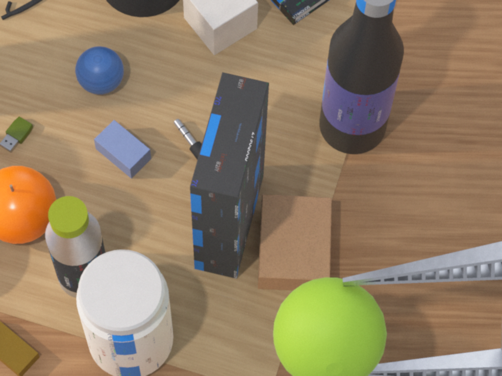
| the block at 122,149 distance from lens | 1255 mm |
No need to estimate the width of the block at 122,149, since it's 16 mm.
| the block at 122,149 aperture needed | 16 mm |
